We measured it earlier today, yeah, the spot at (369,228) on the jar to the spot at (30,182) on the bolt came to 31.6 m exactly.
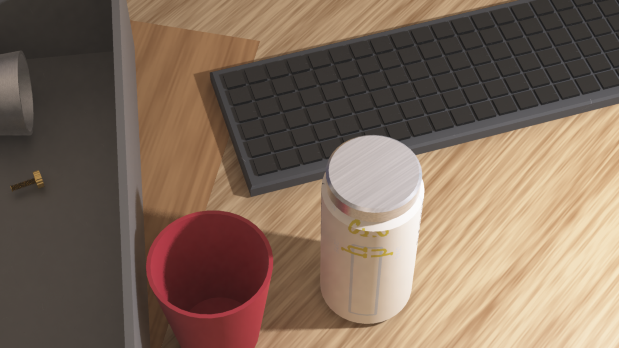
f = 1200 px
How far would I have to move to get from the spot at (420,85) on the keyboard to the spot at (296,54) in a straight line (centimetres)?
11.2 centimeters
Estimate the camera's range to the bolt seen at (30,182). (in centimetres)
96.3 centimeters
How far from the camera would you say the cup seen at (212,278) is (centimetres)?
89.3 centimeters
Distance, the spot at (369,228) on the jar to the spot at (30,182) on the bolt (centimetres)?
Roughly 31.6 centimeters. The 31.6 m figure must have the wrong number or unit.
